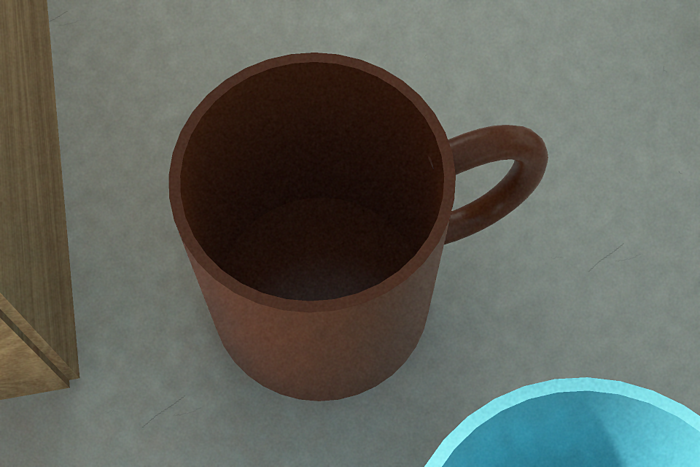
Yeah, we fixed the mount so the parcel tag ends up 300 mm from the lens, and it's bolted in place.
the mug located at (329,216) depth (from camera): 367 mm
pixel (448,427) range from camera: 342 mm
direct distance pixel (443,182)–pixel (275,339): 63 mm
